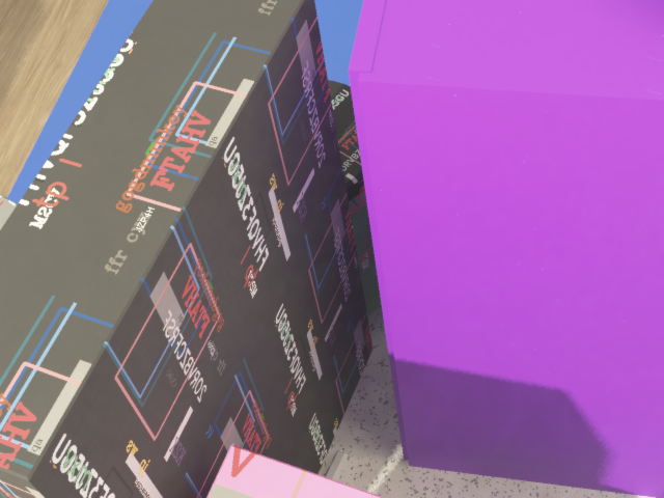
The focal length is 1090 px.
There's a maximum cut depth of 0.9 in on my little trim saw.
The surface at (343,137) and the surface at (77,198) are 8.9 in apart.
